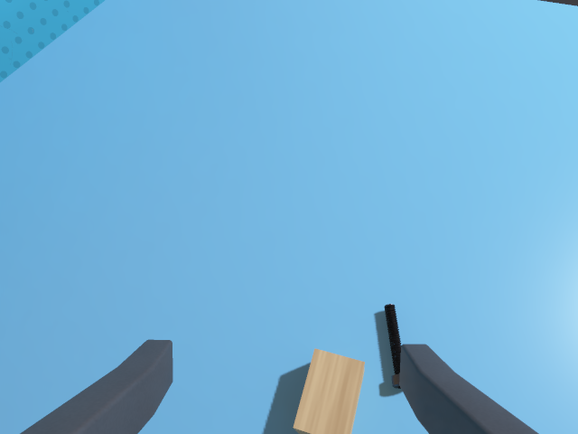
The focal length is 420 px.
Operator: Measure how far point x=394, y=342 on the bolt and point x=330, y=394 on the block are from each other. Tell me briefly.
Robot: Close to 4.5 cm.
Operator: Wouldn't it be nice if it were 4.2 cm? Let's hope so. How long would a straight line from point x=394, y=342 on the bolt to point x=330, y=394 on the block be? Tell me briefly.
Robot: ~4.5 cm
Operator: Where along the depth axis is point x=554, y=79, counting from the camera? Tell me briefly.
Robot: It's roughly 31.2 cm from the lens.
